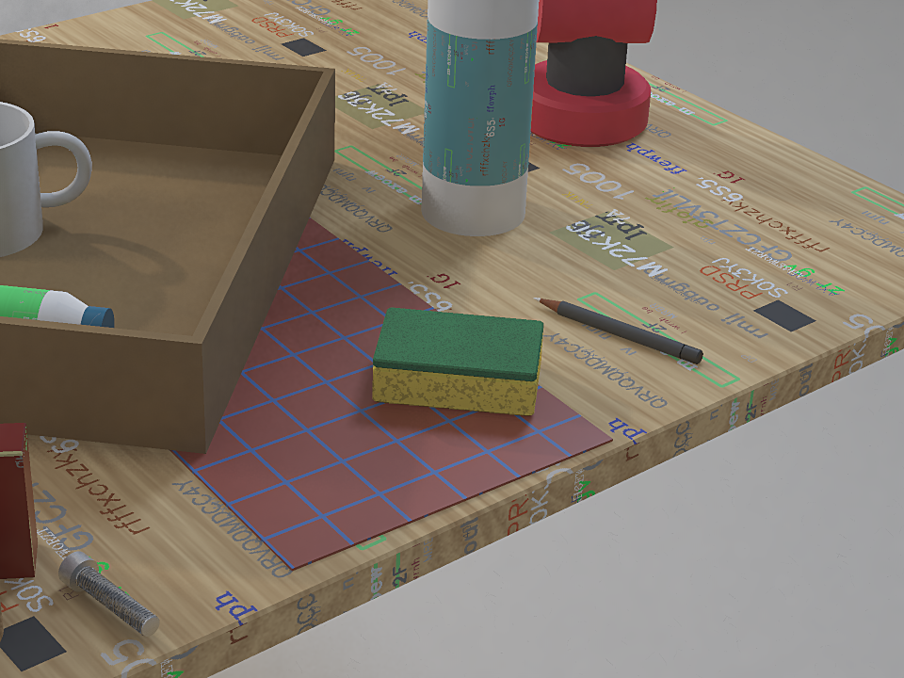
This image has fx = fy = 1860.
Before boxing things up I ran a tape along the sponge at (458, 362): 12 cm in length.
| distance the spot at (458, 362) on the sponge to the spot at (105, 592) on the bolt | 32.8 cm |
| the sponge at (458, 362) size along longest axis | 12 cm |
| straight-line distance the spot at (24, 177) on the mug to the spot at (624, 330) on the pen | 50.3 cm |
